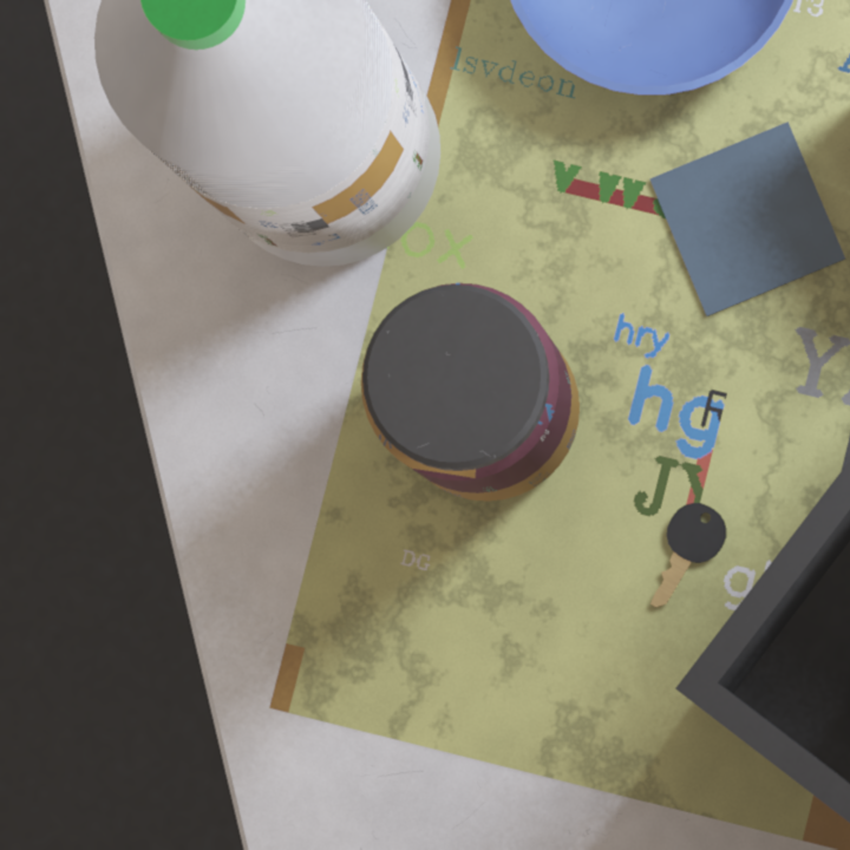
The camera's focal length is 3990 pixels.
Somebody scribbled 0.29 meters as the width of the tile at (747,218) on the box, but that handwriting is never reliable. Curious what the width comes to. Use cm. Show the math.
Depth ≈ 151.2 cm
Edge pixels: (678, 247), (816, 190)
Span in the image = √((816 - 678)² + (247 - 190)²) = 149 px
Real span = depth × span in the image / focal length = 151.2 × 149 / 3990 = 5.6 cm
